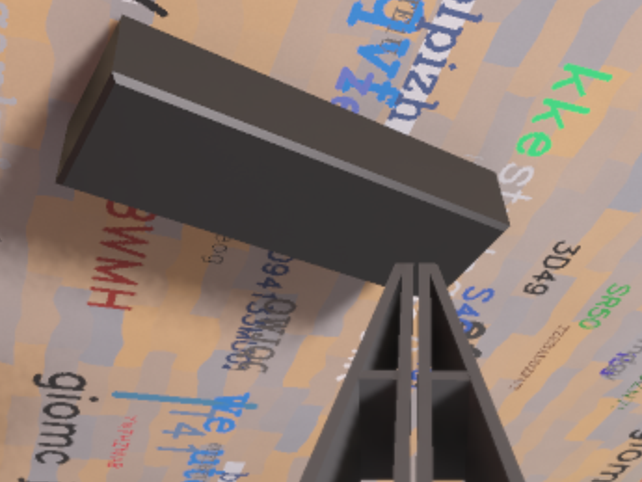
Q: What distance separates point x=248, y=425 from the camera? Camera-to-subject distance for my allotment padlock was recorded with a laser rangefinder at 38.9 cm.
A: About 31 cm
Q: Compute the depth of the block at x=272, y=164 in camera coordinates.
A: About 18.8 cm
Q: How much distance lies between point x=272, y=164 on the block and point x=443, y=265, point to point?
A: About 5.5 cm
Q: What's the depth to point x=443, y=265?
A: About 21.6 cm
